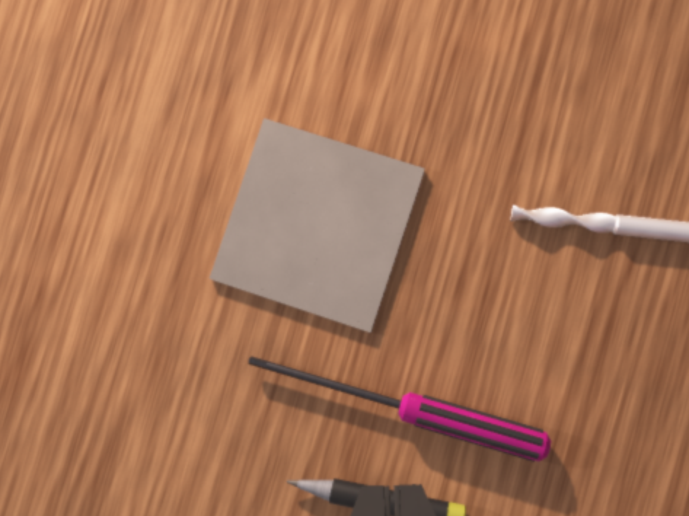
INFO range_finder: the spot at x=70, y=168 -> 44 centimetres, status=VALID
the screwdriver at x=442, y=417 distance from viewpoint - 38.2 centimetres.
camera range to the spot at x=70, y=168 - 44 centimetres.
